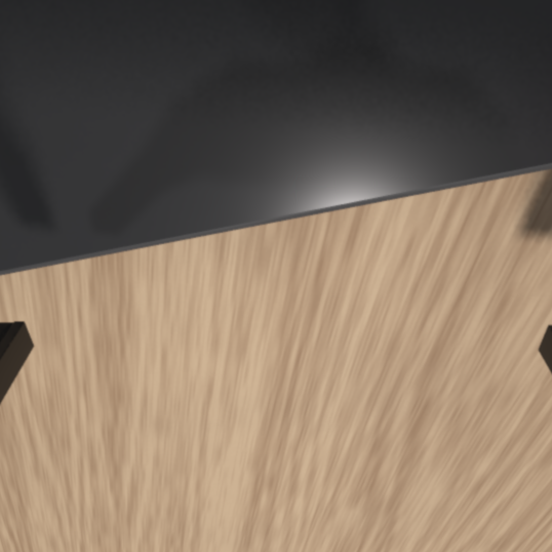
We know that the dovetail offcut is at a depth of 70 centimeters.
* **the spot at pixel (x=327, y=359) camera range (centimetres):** 13.7
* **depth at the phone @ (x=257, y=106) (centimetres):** 9.3
